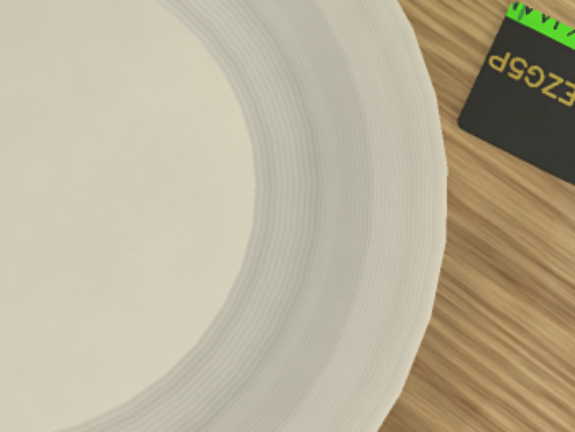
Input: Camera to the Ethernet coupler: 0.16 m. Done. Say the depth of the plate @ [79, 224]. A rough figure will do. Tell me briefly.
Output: The z-distance from the camera to the plate @ [79, 224] is 0.26 m.
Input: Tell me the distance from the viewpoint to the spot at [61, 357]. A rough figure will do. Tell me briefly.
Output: The camera is separated from the spot at [61, 357] by 0.25 m.
